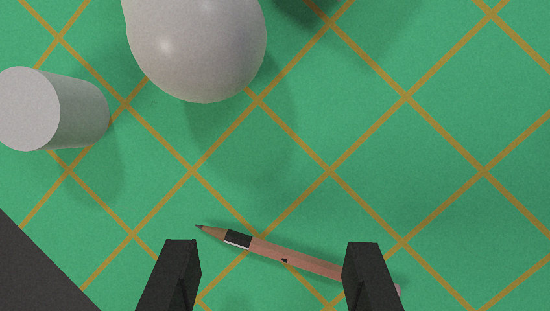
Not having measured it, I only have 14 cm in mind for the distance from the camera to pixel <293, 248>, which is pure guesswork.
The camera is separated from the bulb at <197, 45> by 8.7 cm.
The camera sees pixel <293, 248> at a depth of 13.9 cm.
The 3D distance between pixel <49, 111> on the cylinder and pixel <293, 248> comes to 12.1 cm.
